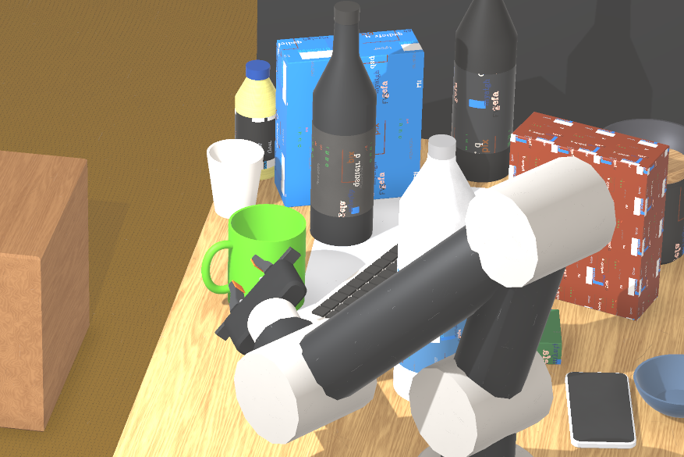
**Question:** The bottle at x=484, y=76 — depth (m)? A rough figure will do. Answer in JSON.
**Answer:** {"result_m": 4.4}

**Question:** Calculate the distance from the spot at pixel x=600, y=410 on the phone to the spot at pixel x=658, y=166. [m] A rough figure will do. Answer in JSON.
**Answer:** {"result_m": 0.3}

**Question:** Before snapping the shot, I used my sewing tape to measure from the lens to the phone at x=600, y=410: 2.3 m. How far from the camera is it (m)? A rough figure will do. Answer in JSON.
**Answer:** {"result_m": 2.3}

